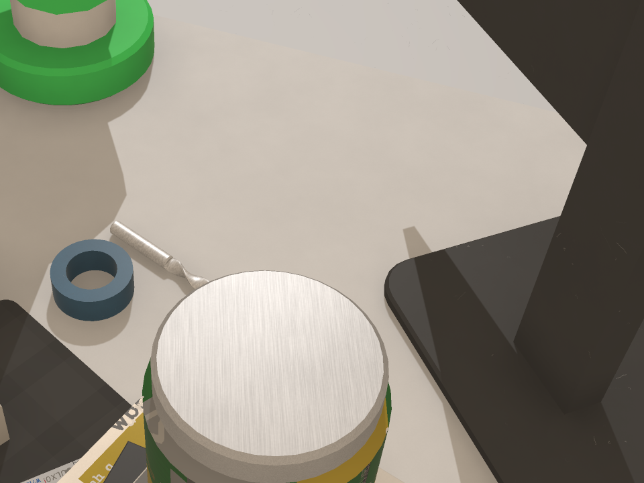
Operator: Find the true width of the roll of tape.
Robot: Approximately 5 cm
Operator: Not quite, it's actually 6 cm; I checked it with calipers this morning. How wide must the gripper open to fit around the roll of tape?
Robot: 6 cm
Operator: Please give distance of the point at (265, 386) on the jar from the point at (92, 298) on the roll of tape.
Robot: Approximately 38 cm
